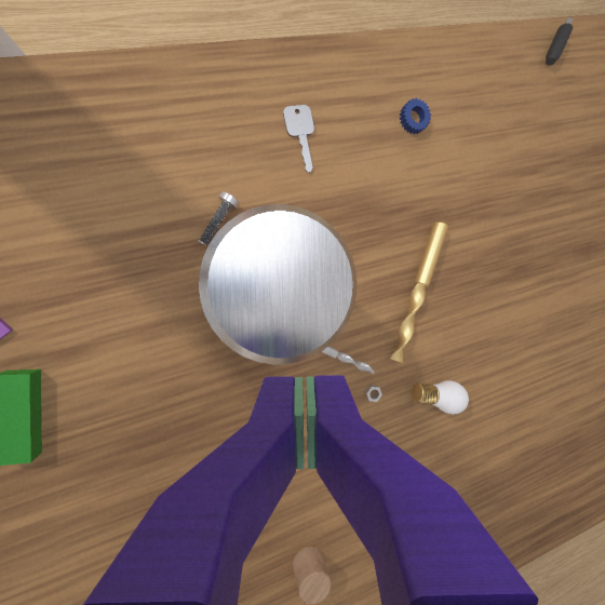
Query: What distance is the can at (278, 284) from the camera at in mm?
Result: 137 mm
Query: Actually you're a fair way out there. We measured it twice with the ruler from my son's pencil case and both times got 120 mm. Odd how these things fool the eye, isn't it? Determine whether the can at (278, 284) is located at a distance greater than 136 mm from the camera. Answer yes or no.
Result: no
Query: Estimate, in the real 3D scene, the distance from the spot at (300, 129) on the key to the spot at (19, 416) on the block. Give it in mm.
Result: 247 mm
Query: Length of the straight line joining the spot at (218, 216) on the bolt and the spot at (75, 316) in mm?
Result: 107 mm
